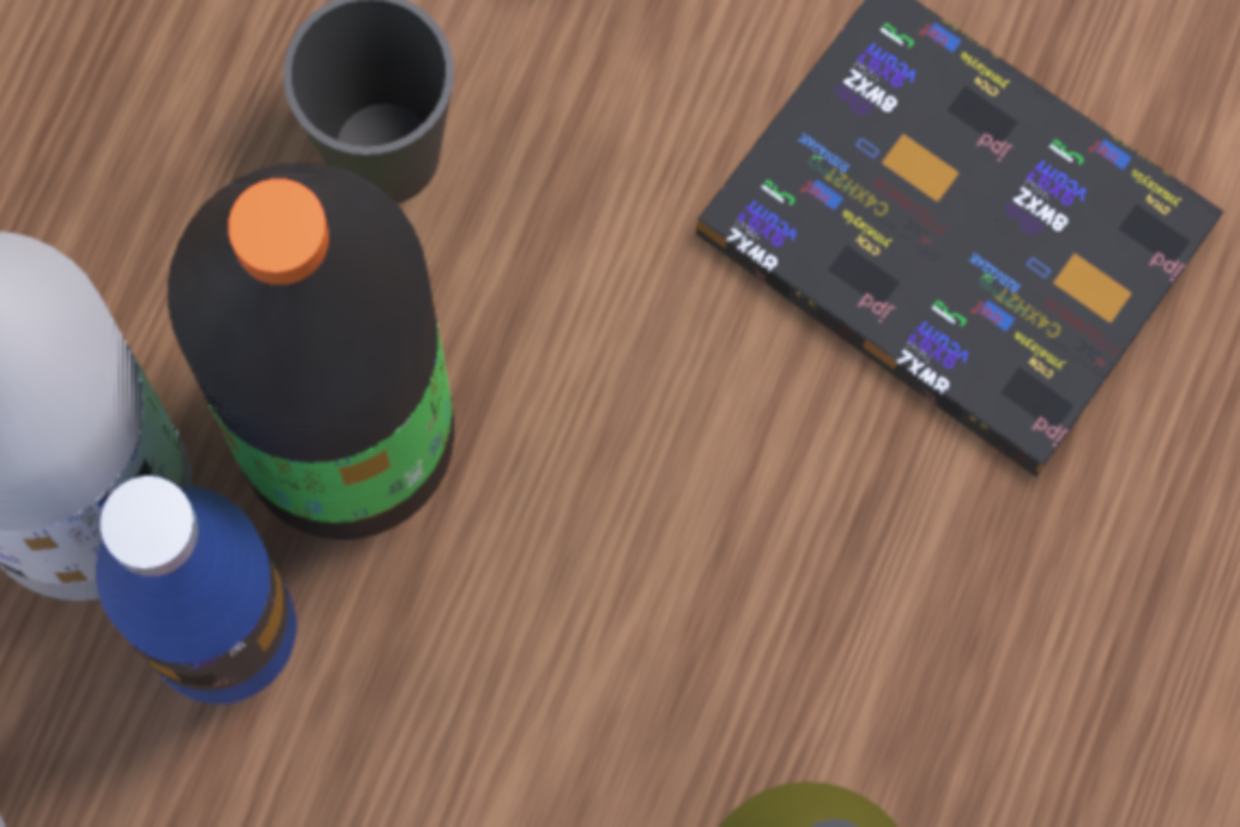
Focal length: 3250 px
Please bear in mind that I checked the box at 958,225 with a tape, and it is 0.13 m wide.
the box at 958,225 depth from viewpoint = 1.02 m
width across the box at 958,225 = 0.13 m
